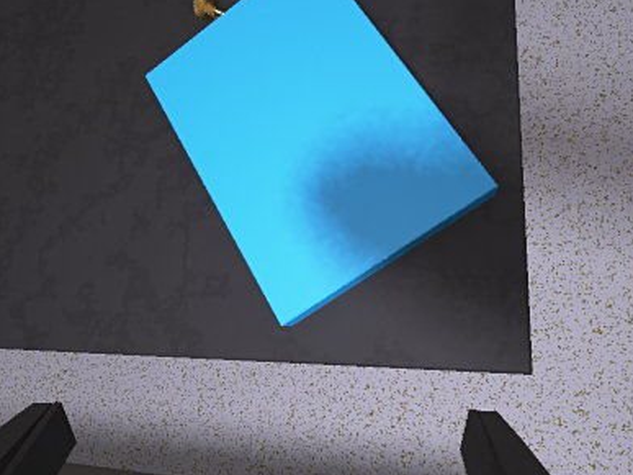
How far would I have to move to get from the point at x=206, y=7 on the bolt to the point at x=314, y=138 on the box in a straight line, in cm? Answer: 16 centimetres
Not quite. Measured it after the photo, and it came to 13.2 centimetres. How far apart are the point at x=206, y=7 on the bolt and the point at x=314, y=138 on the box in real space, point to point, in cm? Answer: 13.2 centimetres
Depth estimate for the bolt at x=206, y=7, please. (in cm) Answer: 30.9 centimetres
